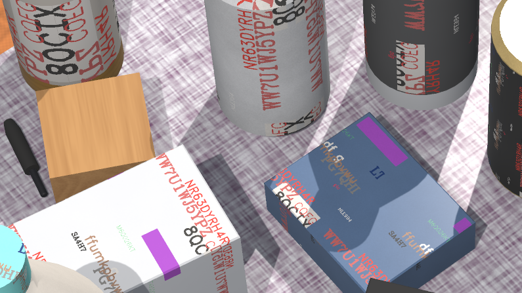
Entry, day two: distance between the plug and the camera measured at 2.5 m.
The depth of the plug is 2.5 m.
